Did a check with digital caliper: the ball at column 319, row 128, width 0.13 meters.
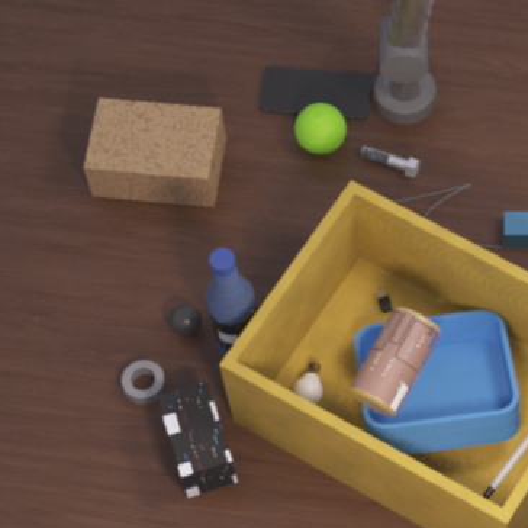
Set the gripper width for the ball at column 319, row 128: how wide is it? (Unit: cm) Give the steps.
Real size ~ 13.0 cm (as stated)
No estimate is needed, so the answer is 13.0 cm.
